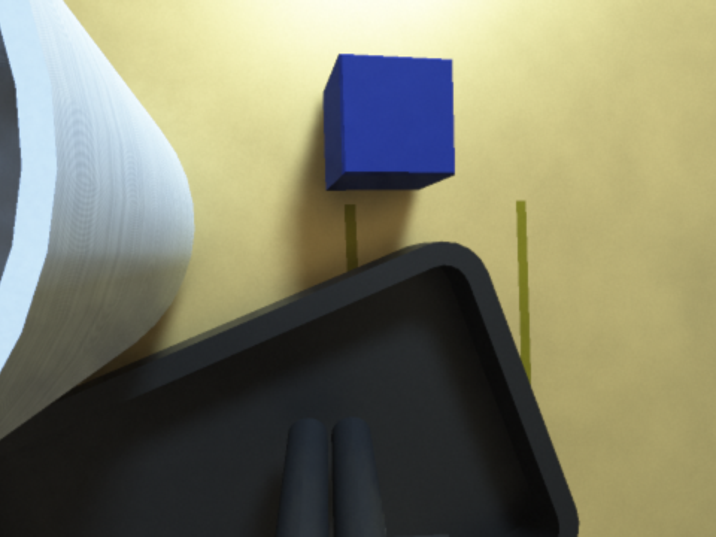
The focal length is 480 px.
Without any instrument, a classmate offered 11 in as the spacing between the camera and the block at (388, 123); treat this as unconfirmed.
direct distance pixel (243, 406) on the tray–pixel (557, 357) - 4 in.
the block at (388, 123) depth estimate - 5 in.
